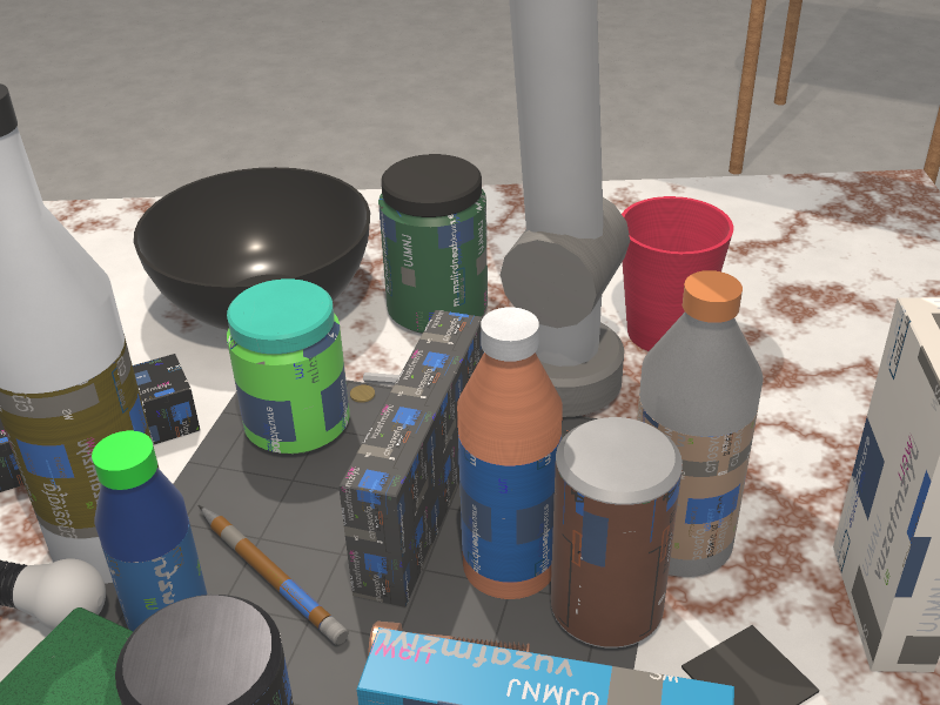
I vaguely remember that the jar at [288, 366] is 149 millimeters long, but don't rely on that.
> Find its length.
117 millimeters
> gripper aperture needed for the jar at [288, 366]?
73 millimeters
